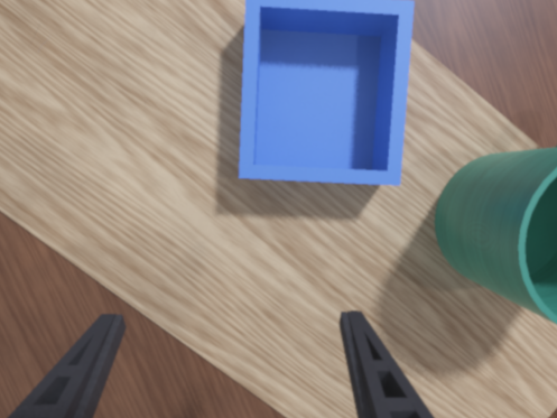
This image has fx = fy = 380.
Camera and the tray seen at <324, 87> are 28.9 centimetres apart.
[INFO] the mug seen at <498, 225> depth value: 22 centimetres
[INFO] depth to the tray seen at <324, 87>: 28.9 centimetres
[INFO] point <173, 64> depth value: 28.8 centimetres
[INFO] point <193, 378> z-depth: 31.4 centimetres
